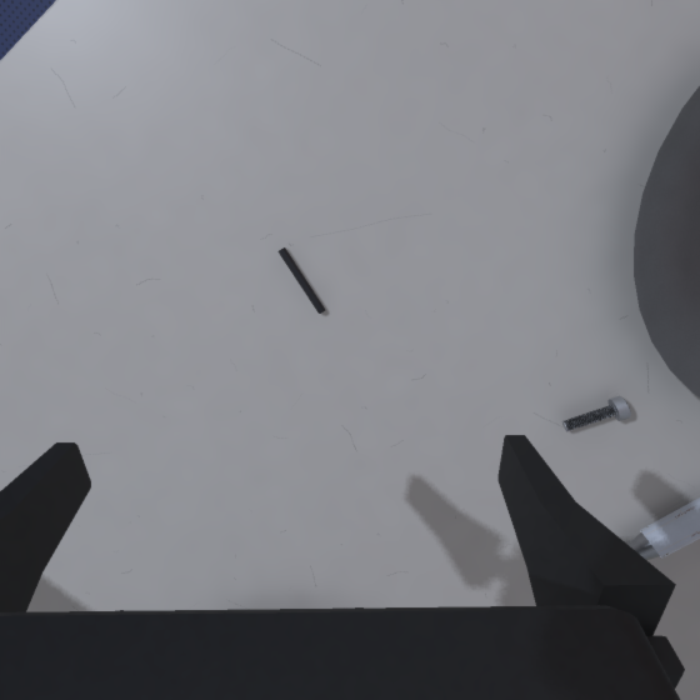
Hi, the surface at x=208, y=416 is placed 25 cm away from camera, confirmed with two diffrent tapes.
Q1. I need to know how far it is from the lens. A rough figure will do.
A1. 25 cm

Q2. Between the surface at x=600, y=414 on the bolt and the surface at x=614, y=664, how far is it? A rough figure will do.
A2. 20 cm

